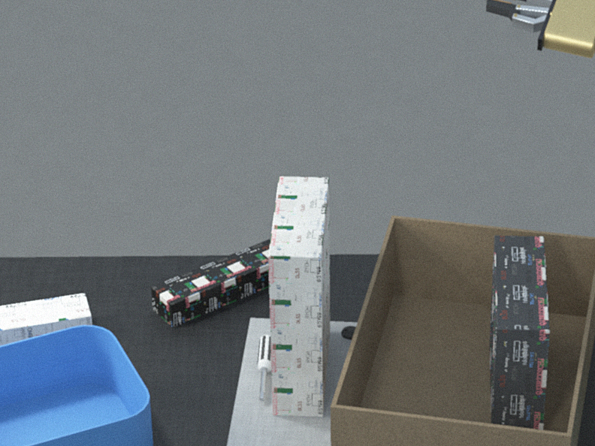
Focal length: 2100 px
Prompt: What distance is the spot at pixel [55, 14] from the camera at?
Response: 5.2 meters

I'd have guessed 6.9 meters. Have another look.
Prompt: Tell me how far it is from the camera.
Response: 5.2 meters

